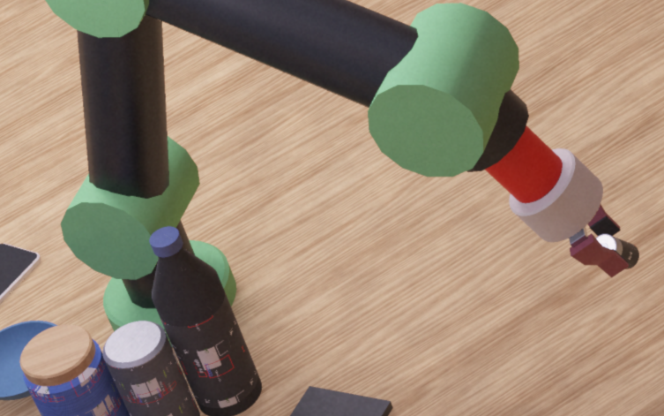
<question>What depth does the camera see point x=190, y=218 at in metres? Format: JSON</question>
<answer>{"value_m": 2.56}</answer>
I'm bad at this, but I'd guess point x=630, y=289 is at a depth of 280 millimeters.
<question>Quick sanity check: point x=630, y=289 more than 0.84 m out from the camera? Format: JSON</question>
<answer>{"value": true}</answer>
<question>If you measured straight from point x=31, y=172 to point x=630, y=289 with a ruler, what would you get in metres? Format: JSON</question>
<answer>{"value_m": 0.81}</answer>
